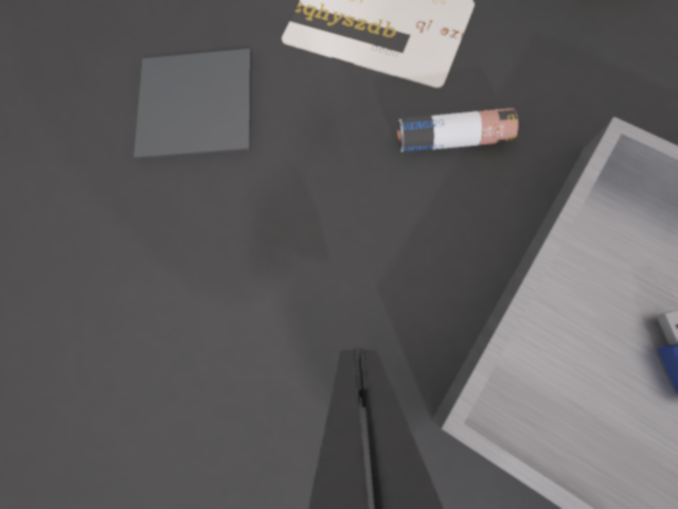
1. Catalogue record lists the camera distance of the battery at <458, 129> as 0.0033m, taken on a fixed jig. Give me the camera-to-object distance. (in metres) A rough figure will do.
It looks closer to 0.19m, so I'd double-check that 0.0033m.
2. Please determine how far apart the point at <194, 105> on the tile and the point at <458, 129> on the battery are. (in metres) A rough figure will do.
~0.13m
